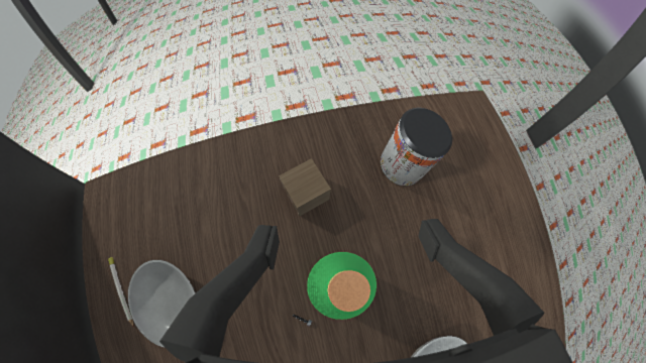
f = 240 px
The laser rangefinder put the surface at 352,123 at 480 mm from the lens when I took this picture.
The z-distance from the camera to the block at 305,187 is 369 mm.
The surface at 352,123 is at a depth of 480 mm.
